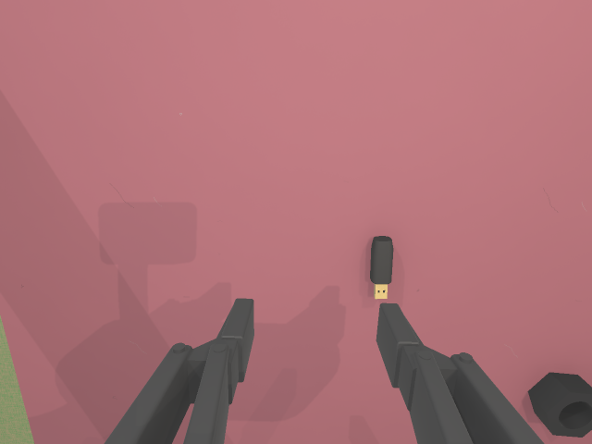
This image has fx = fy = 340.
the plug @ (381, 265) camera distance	21.8 centimetres
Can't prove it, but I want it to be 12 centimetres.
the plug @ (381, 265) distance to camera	21.8 centimetres
